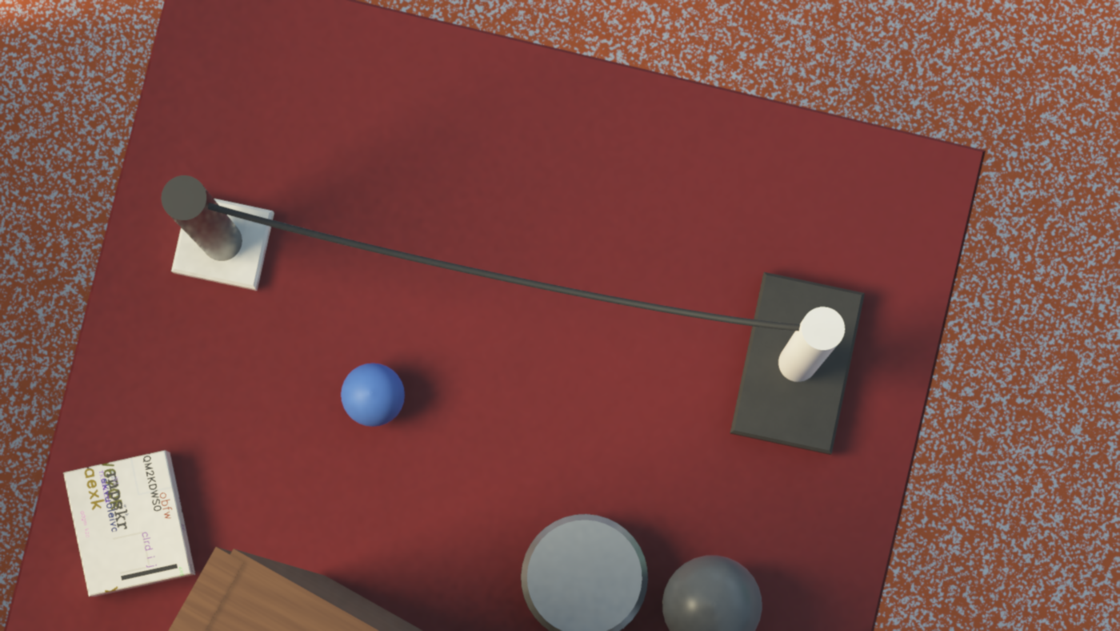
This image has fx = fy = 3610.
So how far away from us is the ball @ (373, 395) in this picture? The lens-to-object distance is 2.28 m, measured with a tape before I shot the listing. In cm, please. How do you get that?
Depth = 228.0 cm (your figure)
There's nothing to calculate: the depth is 228.0 cm.
